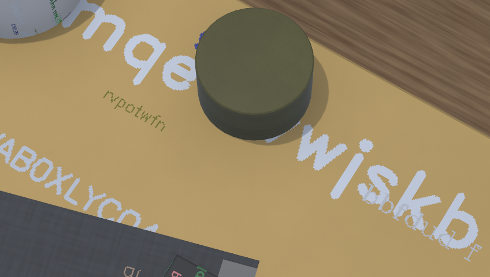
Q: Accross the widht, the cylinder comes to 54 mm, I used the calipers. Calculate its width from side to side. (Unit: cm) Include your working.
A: Physical size = 5.4 cm, as given
So the width is 5.4 cm.
